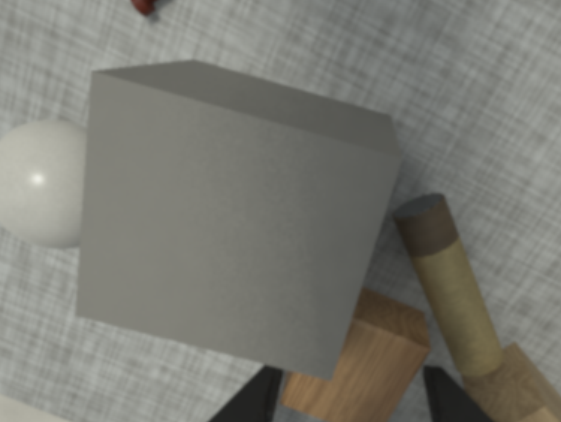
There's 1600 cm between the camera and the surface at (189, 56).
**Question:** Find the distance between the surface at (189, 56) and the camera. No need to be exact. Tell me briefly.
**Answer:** I think there's been a mix-up: it looks like 17 cm, not 1600 cm.

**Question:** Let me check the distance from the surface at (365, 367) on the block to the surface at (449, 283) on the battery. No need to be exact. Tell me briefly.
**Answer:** About 4 cm, straight-line.

